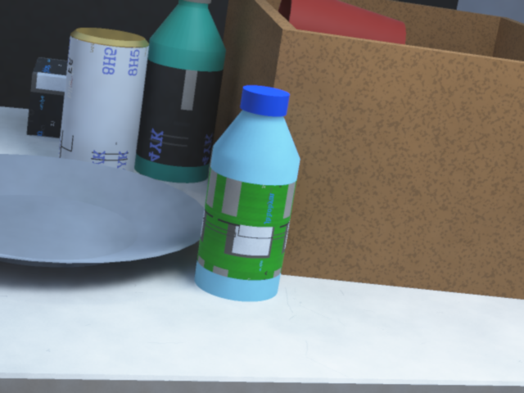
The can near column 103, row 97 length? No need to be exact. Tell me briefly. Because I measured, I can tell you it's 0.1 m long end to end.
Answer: 0.1 m, going by the figure you gave.
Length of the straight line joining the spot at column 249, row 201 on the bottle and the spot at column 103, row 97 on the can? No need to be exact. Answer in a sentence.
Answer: I get 0.22 m.
